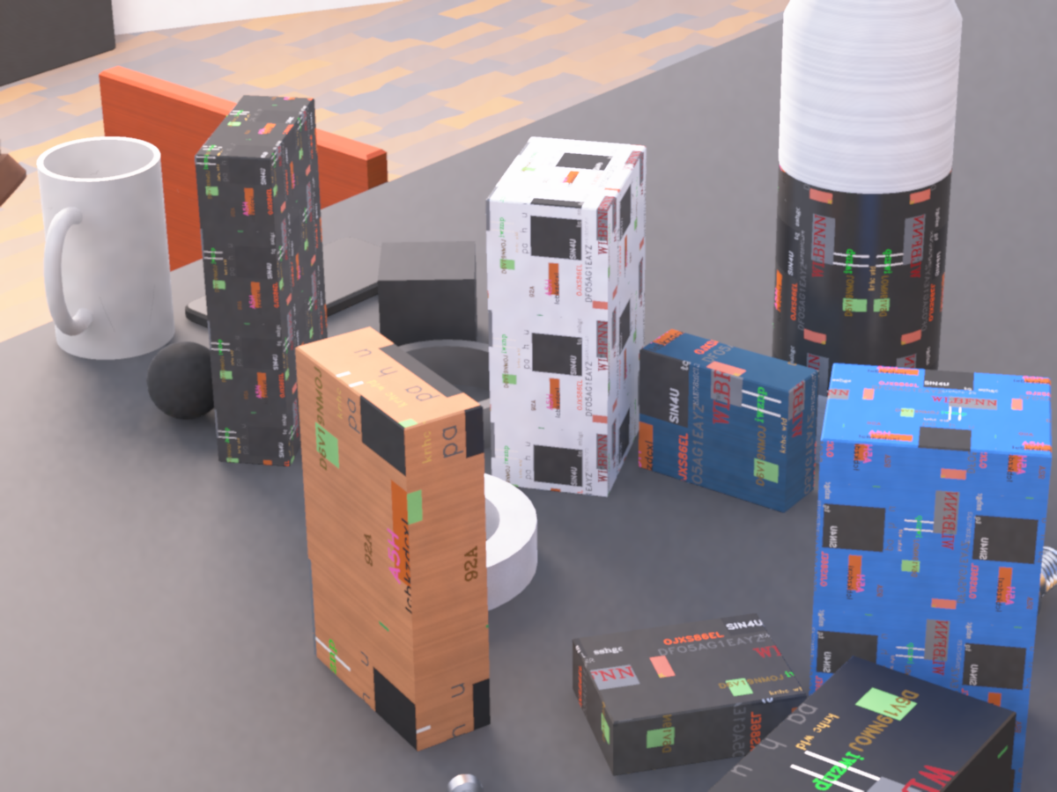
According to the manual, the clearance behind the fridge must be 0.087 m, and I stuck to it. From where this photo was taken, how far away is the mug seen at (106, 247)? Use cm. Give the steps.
Physical size ≈ 13.0 cm
Edges: (95, 138), (114, 358)
Apparent size = √((114 − 95)² + (358 − 138)²) = 221 px
Focal length ≈ 2450 px
Depth = focal length × physical size ÷ apparent size = 2450 × 13.0 ÷ 221 = 144.1 cm
